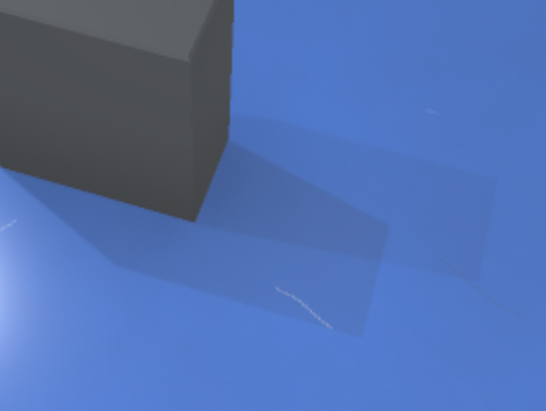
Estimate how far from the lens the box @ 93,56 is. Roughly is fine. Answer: 0.17 m
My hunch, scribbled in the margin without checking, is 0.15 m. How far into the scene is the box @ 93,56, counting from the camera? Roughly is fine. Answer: 0.17 m
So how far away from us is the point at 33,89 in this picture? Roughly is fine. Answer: 0.19 m
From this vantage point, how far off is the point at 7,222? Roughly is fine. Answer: 0.22 m
